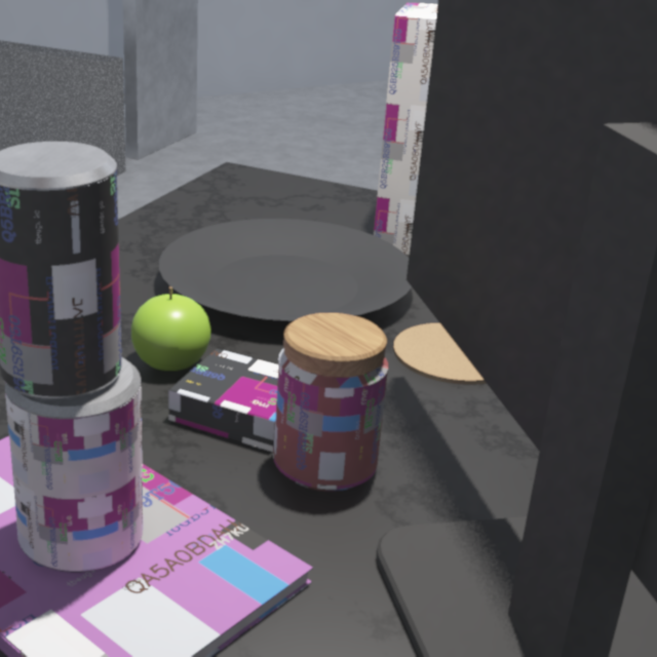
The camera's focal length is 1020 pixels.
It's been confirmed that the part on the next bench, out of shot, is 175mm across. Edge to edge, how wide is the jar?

67mm

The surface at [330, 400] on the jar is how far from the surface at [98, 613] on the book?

192mm

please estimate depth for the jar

629mm

